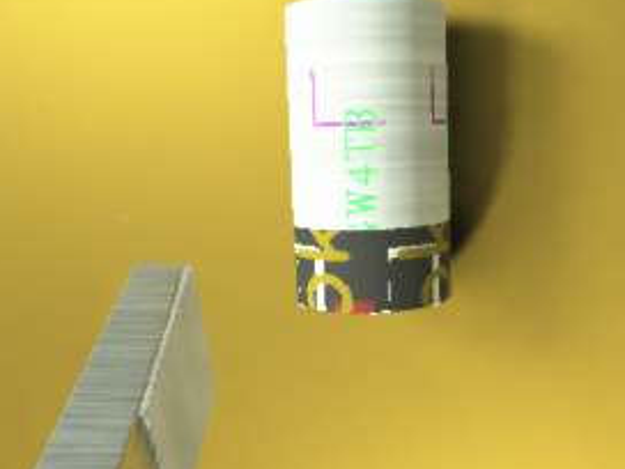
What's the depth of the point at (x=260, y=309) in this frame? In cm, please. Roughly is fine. The camera is 20 centimeters from the point at (x=260, y=309).
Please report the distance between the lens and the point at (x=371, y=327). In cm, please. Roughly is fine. Close to 19 centimeters.
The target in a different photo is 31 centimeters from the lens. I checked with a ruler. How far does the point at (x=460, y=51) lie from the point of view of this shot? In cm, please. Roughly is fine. Somewhere near 17 centimeters.
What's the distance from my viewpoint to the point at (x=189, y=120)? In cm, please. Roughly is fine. It's 21 centimeters away.
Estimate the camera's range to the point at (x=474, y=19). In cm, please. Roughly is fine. About 16 centimeters from the camera.
